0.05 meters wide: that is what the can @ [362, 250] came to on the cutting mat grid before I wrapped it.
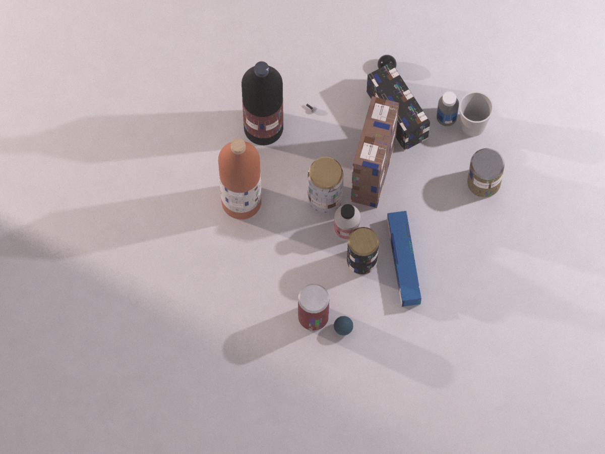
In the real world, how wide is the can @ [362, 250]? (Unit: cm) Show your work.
True size ≈ 5.0 cm, as given
There's nothing to calculate: the width is 5.0 cm.
